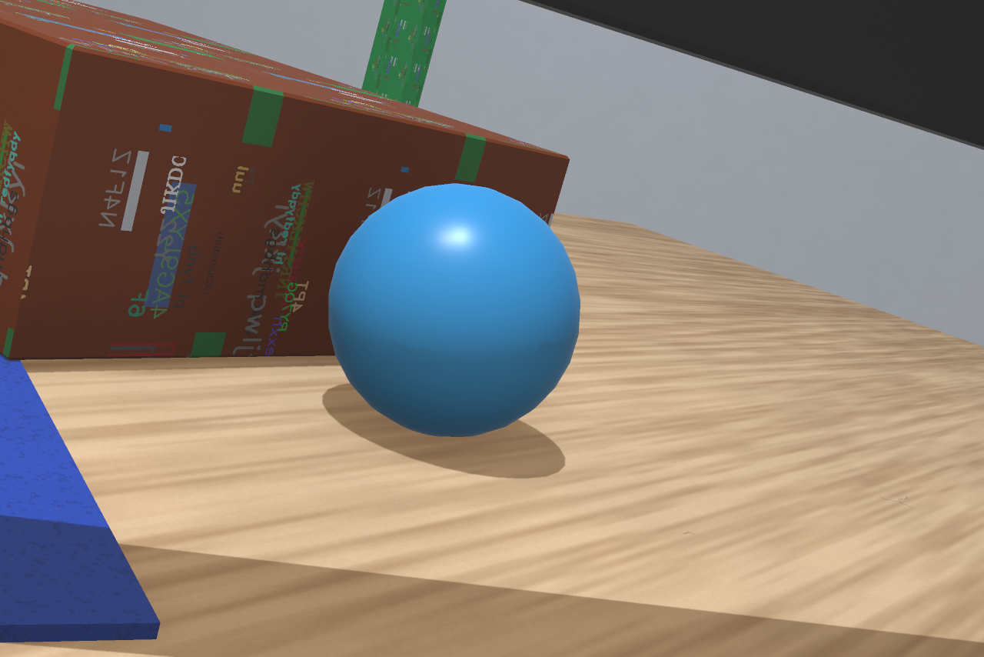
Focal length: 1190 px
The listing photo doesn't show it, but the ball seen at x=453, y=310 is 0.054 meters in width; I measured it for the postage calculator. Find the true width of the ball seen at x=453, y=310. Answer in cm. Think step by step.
Actual size = 5.4 cm, as given
Answer: 5.4 cm
